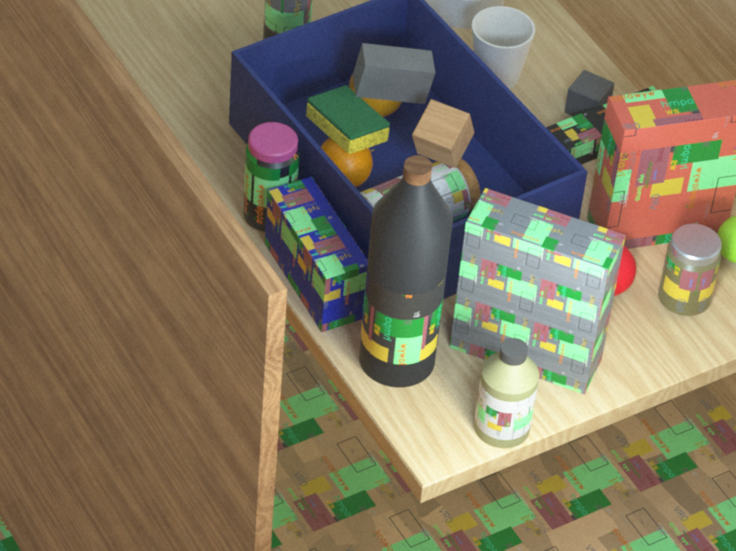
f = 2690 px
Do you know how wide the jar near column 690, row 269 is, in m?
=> 0.06m
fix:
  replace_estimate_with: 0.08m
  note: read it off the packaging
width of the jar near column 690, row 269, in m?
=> It's 0.08m, as stated.
